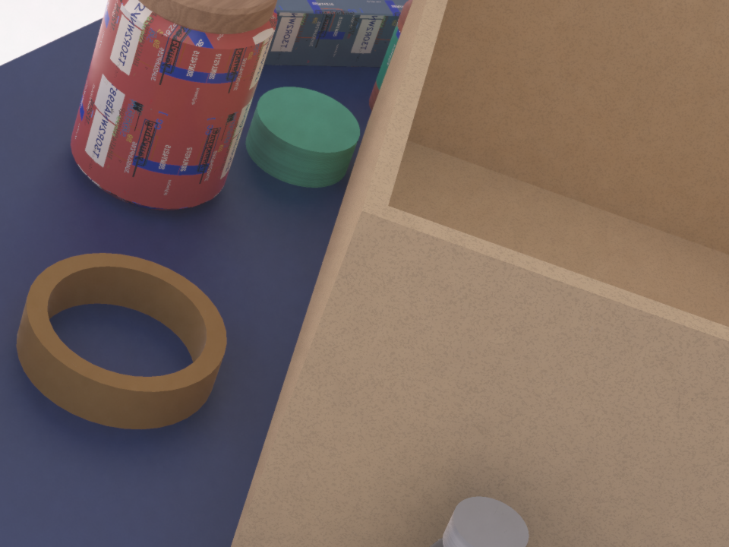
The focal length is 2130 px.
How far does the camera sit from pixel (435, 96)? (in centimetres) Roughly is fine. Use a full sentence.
In camera coordinates, pixel (435, 96) has a depth of 120 cm.

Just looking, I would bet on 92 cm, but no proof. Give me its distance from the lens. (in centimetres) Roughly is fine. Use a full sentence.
The distance between the lens and pixel (435, 96) is 120 cm.

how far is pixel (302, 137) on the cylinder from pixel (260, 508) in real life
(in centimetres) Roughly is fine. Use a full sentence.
Taking depth into account, pixel (302, 137) on the cylinder and pixel (260, 508) are 33 cm apart.

